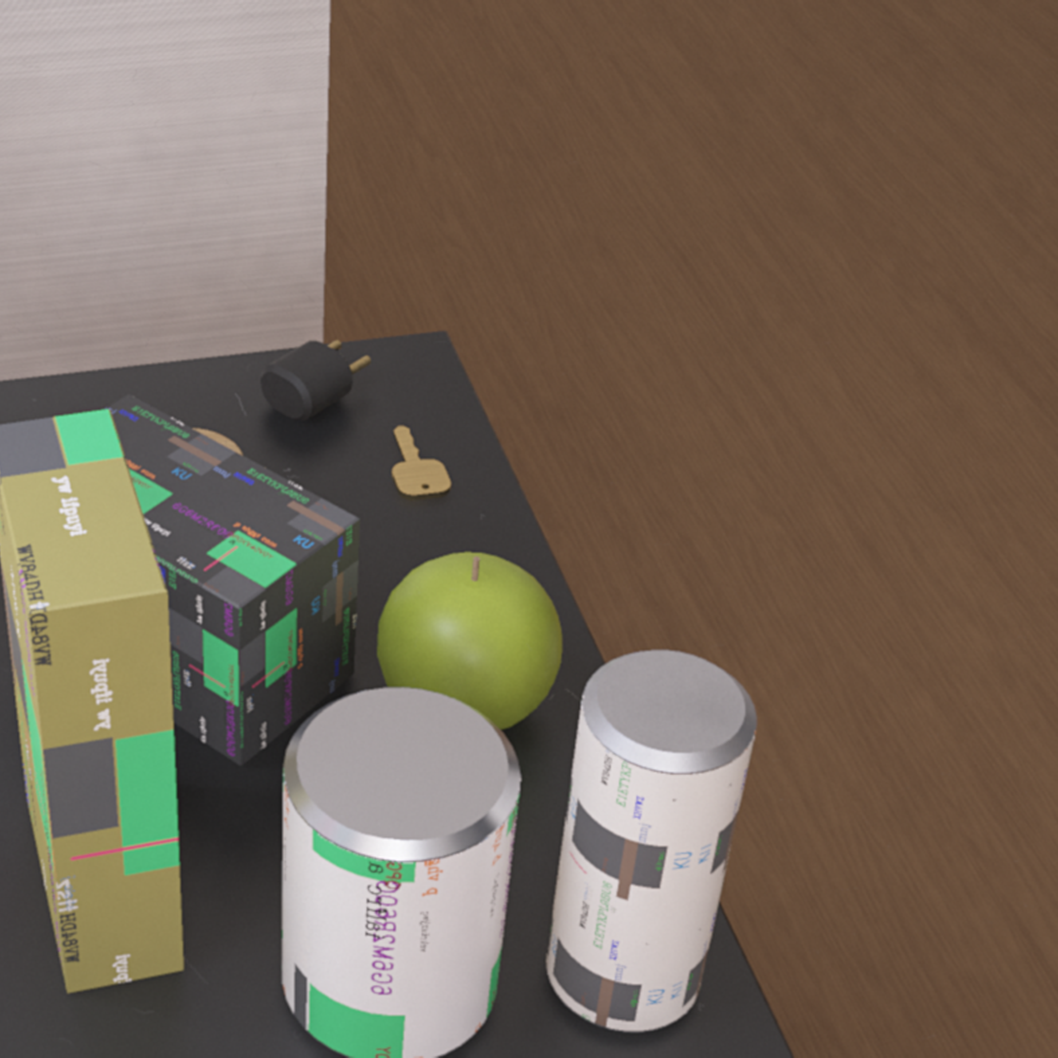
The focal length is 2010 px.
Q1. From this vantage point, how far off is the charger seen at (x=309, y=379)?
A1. 36.8 inches

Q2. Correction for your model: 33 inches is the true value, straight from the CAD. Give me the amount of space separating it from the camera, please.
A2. 33 inches

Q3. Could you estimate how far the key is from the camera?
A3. 32.3 inches

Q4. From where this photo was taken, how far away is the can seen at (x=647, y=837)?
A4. 21.8 inches

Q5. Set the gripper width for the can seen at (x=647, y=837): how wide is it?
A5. 1.8 inches

